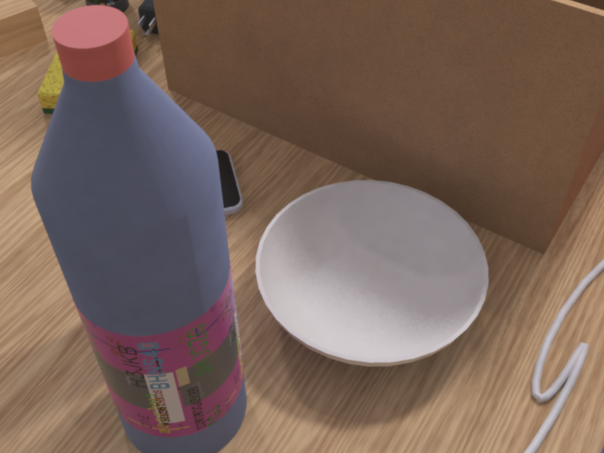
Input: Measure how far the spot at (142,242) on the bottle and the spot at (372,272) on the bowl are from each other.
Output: 0.3 m
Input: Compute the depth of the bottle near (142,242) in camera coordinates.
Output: 0.336 m
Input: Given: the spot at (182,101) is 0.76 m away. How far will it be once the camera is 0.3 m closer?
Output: 0.46 m
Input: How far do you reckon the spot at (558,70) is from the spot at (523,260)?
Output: 0.175 m
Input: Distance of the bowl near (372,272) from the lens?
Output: 0.61 m
